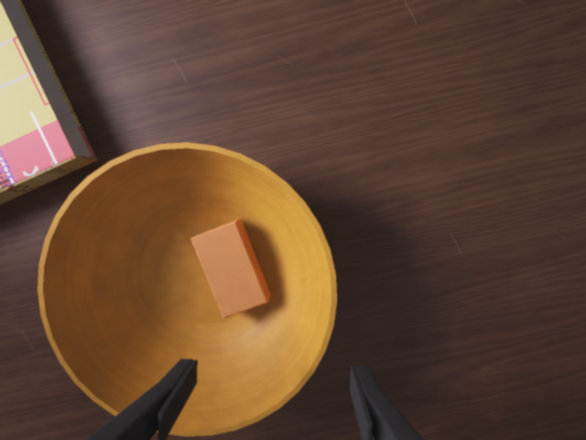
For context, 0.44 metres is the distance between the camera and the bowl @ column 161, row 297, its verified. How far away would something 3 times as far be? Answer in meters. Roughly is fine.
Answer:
1.32 metres
